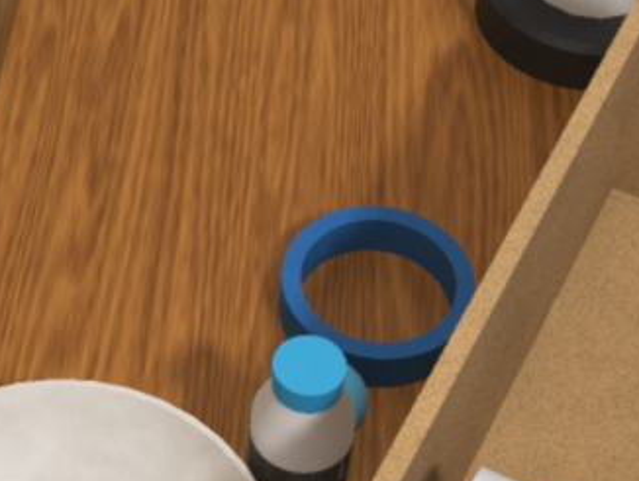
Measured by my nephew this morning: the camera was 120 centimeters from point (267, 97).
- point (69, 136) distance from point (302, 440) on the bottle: 35.5 centimeters
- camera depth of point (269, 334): 107.3 centimeters
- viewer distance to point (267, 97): 120 centimeters
